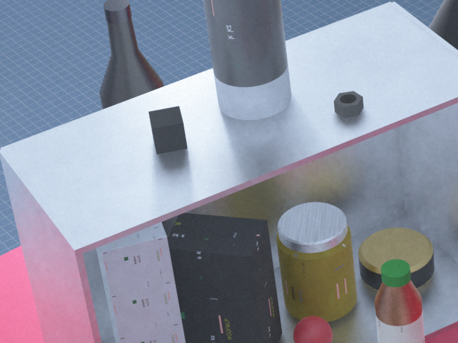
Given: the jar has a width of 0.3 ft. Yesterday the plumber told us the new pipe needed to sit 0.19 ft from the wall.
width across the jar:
0.3 ft
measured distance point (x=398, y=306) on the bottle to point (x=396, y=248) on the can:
0.7 ft
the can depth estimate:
7.5 ft
